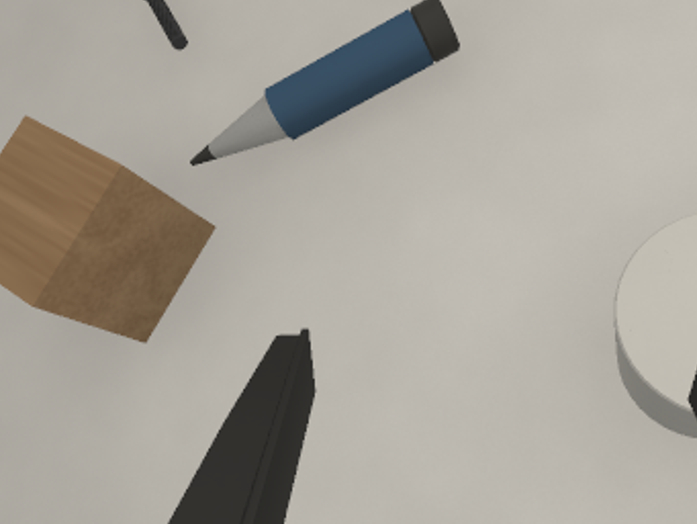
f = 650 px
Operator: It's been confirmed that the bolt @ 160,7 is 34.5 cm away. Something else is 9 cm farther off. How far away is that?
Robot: 43.5 cm
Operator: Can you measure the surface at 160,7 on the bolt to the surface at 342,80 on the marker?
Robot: ~12.8 cm
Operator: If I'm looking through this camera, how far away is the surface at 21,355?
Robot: ~31.7 cm
